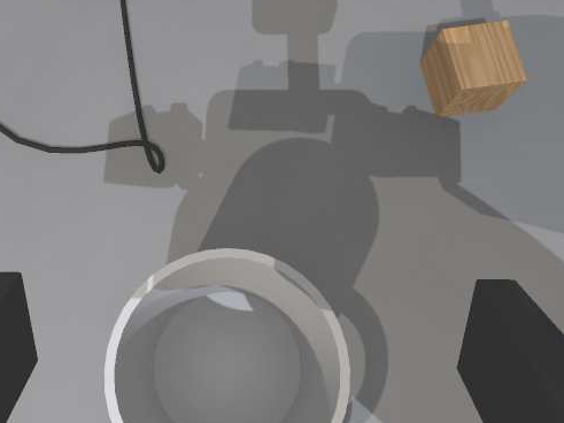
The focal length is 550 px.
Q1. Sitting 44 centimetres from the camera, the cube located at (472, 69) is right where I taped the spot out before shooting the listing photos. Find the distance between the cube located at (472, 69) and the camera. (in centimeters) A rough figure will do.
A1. 44 centimetres

